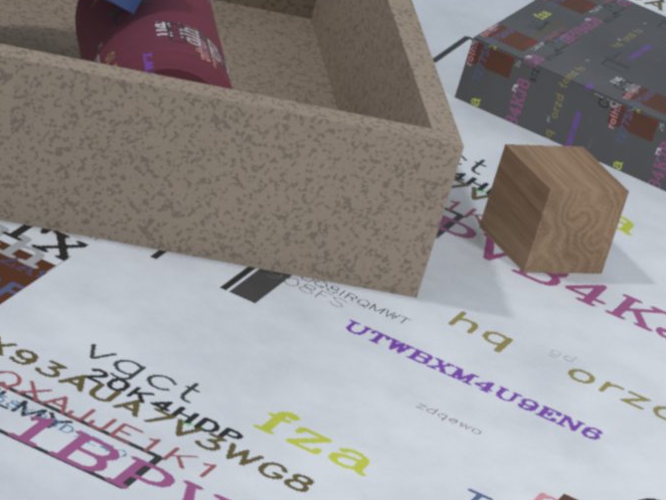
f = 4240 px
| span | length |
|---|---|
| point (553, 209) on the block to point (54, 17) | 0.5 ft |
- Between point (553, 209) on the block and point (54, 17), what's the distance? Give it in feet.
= 0.5
